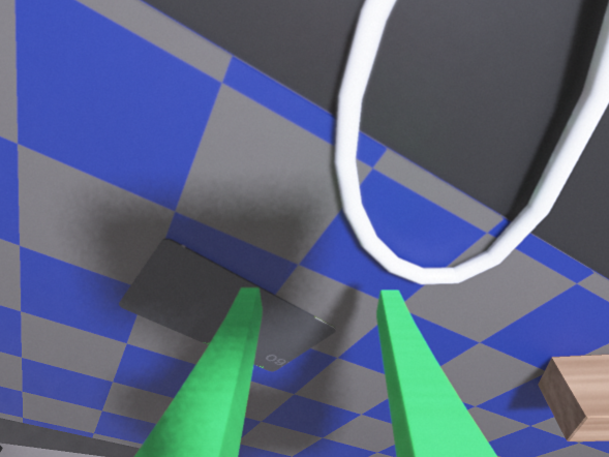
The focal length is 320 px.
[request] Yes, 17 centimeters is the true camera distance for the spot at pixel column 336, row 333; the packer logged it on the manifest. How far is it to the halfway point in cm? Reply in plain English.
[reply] Going by the figure you gave, it's 8.5 centimetres.
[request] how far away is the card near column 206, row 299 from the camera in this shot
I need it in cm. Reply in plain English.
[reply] Seen from the camera, the card near column 206, row 299 lies at a depth of 15.7 centimetres.
